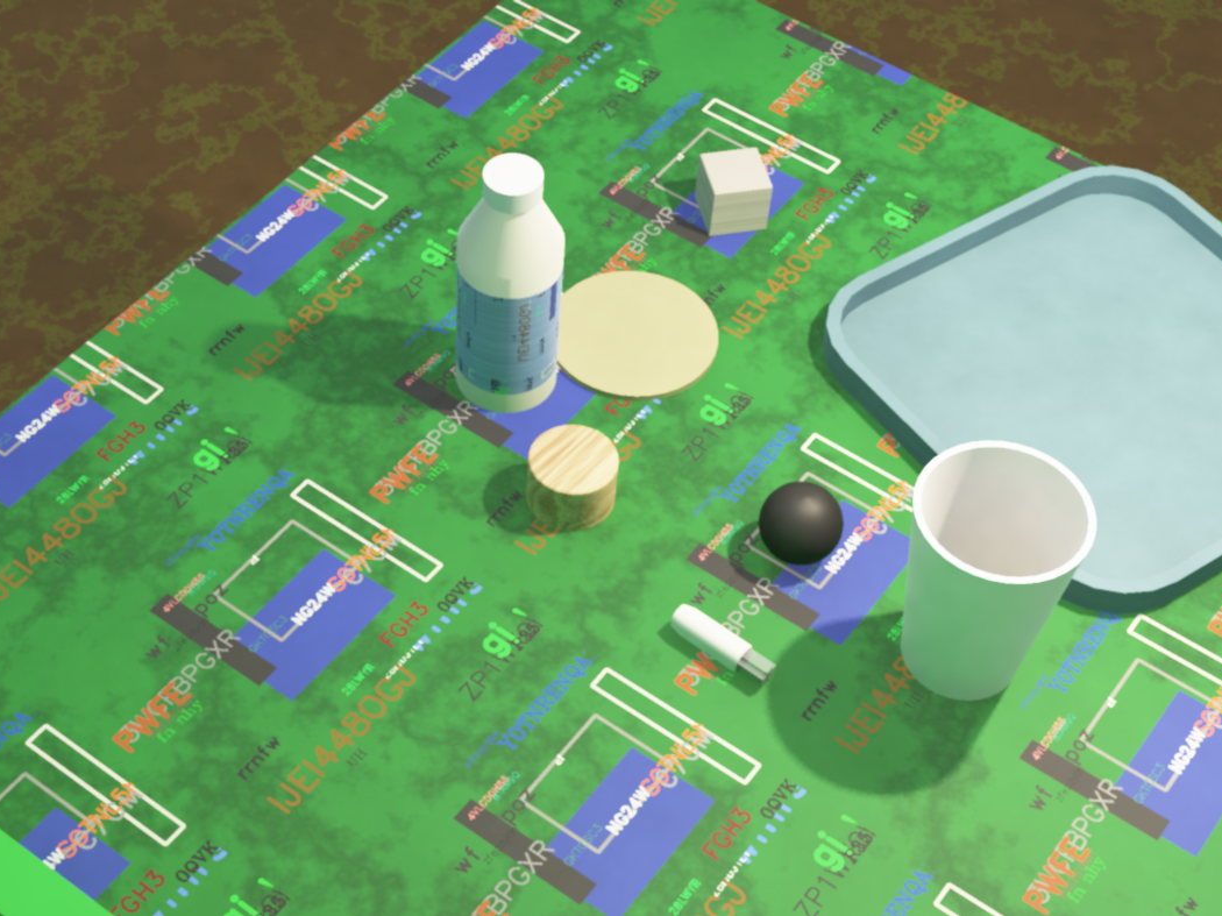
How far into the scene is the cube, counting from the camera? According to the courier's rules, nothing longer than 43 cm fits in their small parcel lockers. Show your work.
Physical size: about 4.6 cm
Endpoints: (695, 196), (772, 186)
Size in pixels = sqrt((772 - 695)^2 + (196 - 186)^2) = 78 px
Focal length: about 2200 px
Distance from the camera = focal length * physical size / size in pixels = 2200 * 4.6 / 78 = 129.7 cm
